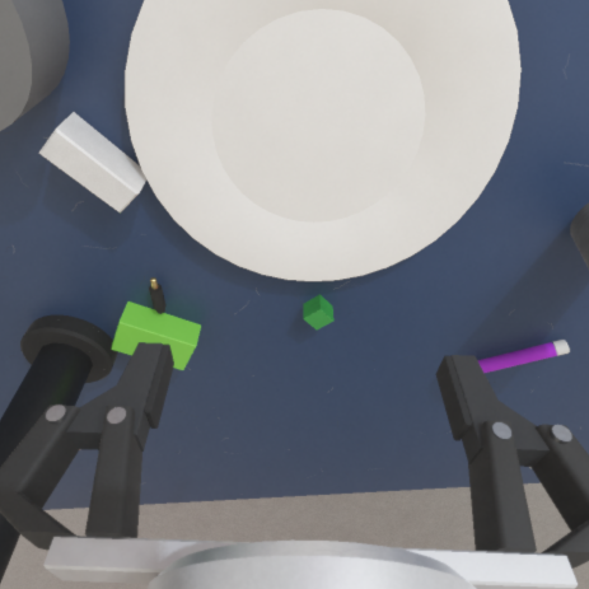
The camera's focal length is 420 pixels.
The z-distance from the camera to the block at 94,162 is 268 mm.
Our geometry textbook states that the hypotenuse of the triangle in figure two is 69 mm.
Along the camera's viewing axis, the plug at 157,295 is 375 mm out.
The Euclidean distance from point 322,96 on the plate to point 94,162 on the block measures 151 mm.
